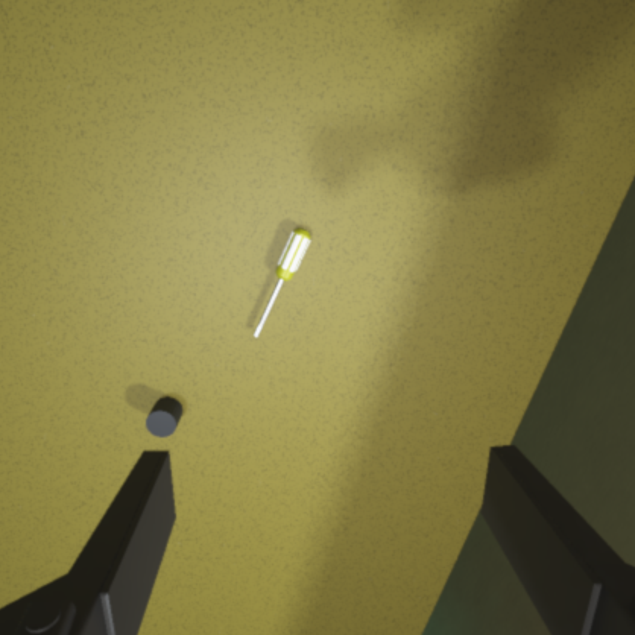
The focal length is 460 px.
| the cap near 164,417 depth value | 39 centimetres |
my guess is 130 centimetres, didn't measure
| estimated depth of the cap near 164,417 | 39 centimetres |
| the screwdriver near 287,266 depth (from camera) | 36.6 centimetres |
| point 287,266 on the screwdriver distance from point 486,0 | 23.5 centimetres |
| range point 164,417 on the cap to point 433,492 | 27.4 centimetres |
